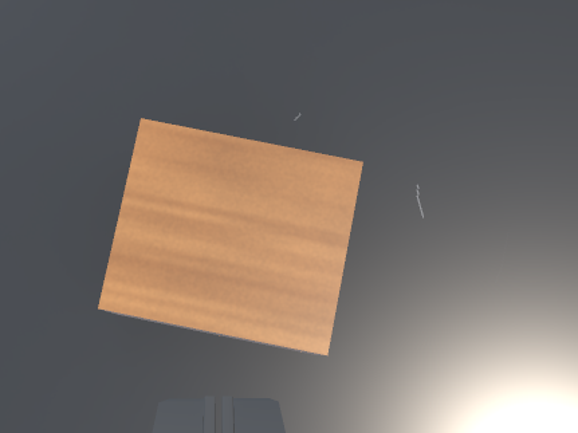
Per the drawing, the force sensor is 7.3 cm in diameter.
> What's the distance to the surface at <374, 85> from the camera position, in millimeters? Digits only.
193
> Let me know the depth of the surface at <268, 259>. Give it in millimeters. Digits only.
159
